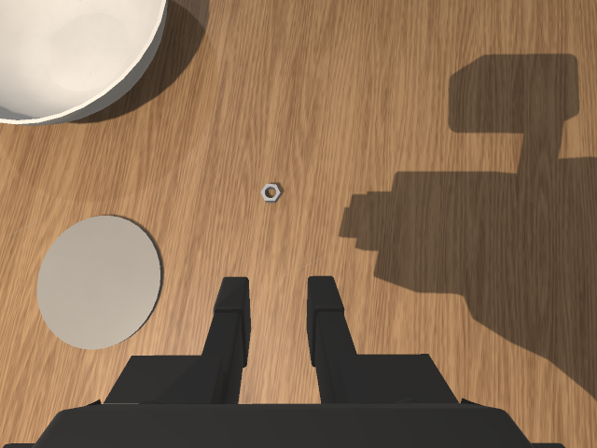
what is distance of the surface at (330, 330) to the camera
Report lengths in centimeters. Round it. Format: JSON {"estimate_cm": 7}
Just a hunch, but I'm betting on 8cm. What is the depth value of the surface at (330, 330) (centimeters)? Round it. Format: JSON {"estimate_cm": 7}
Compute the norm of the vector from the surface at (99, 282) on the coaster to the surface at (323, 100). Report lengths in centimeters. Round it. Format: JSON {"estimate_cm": 22}
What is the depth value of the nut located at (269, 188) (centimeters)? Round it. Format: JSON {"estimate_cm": 23}
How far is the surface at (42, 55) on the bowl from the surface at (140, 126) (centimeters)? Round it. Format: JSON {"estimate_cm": 12}
